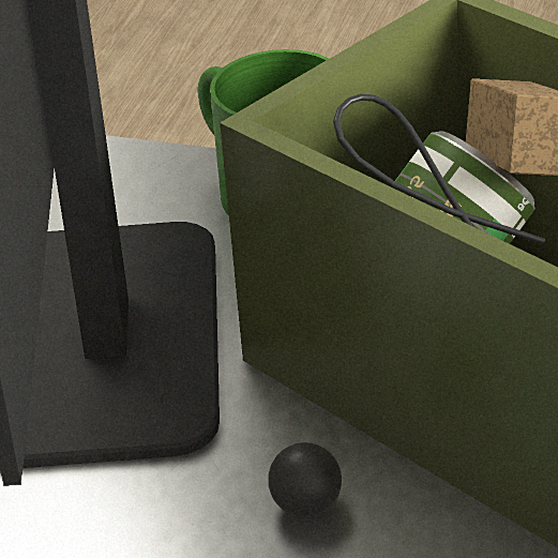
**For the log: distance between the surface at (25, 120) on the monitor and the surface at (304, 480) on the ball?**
Roughly 9.4 inches.

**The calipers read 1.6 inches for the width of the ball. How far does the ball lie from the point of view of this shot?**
Roughly 40 inches.

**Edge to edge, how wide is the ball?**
1.6 inches.

